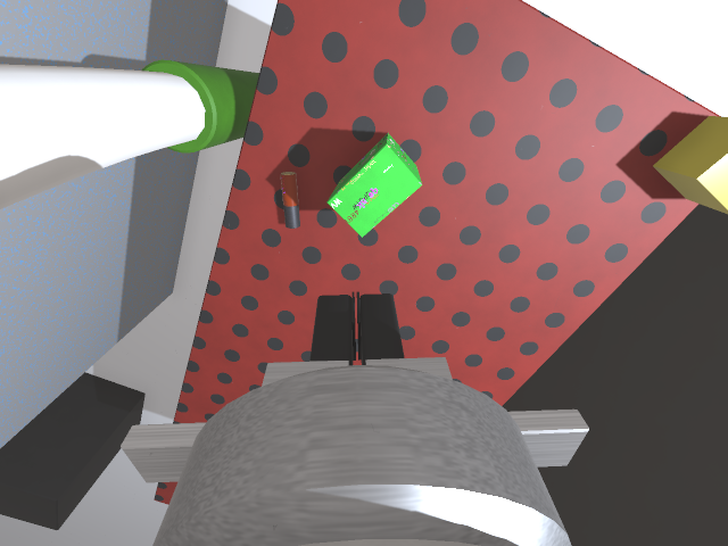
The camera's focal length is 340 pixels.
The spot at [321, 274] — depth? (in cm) ~46.5 centimetres
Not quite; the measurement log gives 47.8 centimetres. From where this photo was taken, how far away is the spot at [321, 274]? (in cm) 47.8 centimetres
